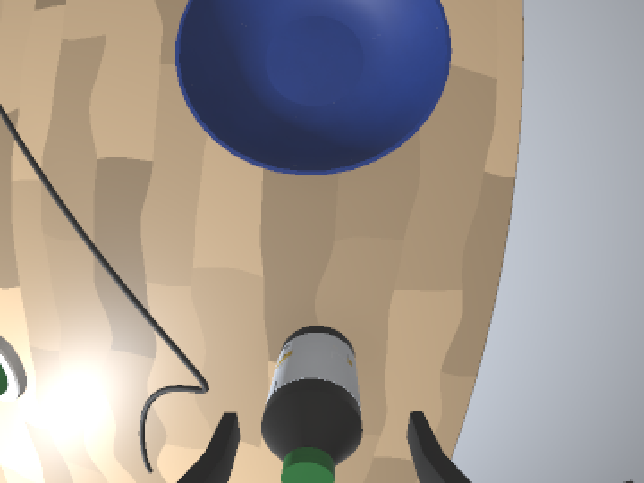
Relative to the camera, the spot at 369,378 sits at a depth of 334 millimeters.
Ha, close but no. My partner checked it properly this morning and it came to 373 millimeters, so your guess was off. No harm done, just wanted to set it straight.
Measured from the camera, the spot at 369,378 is 373 millimeters away.
